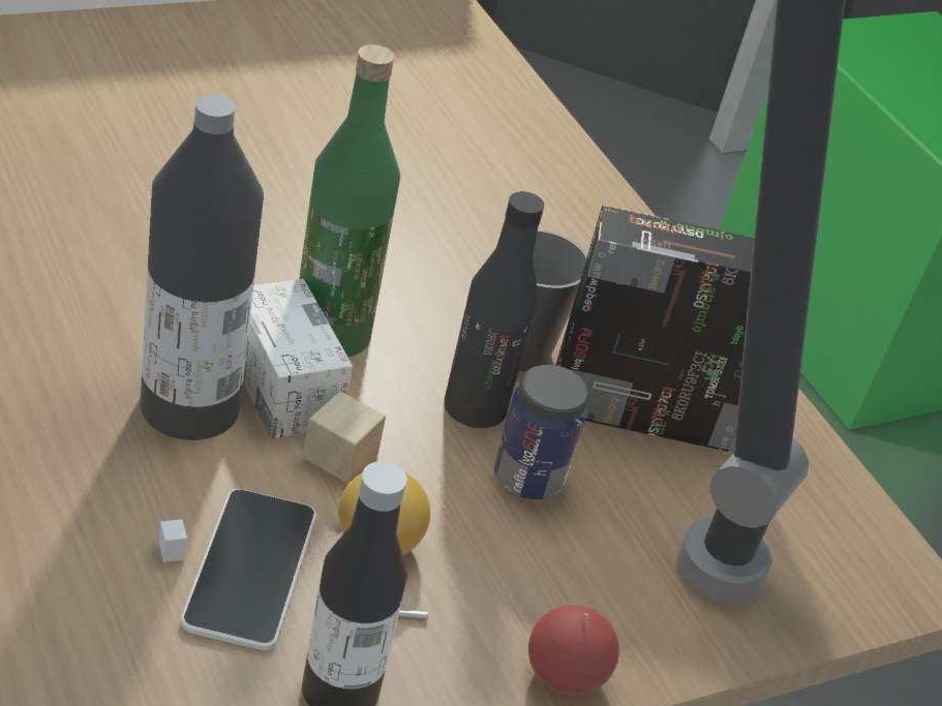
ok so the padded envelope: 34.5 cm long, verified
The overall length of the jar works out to 11.9 cm.
